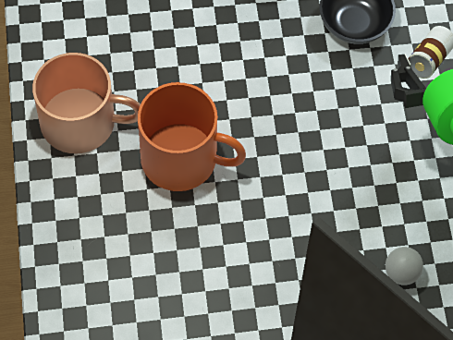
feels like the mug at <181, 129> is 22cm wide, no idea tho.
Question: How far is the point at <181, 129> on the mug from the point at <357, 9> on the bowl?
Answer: Roughly 27cm in a straight line.

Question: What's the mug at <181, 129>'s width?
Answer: The mug at <181, 129>: about 10cm.

